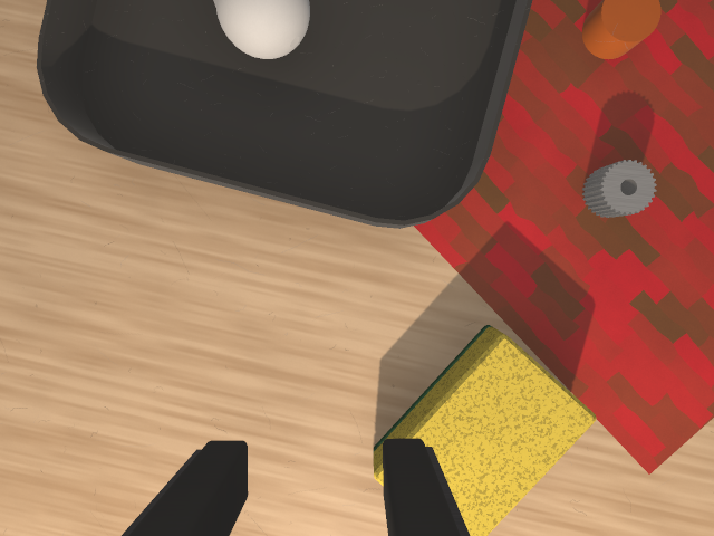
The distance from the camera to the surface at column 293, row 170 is 0.266 m.
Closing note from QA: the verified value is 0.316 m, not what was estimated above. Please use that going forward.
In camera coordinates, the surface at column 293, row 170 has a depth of 0.316 m.
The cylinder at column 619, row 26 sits 0.285 m from the camera.
